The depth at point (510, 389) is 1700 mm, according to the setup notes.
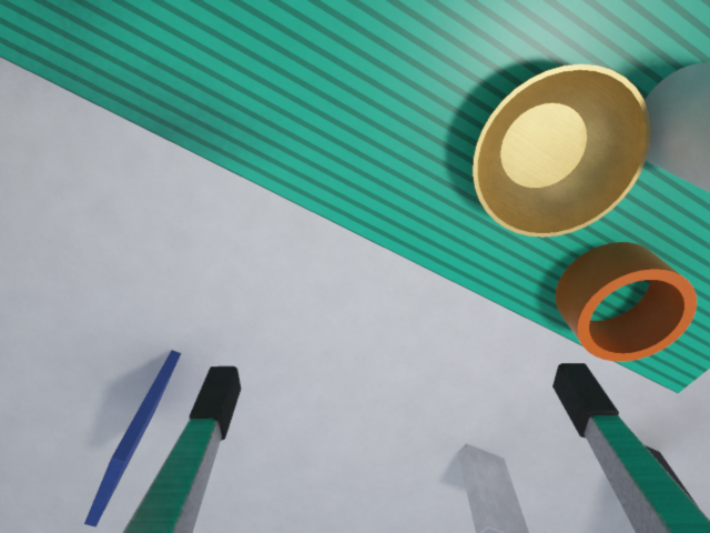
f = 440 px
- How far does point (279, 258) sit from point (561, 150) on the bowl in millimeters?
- Straight line: 1159 mm.
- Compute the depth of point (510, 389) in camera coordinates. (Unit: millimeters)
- According to the information above, 1700 mm.
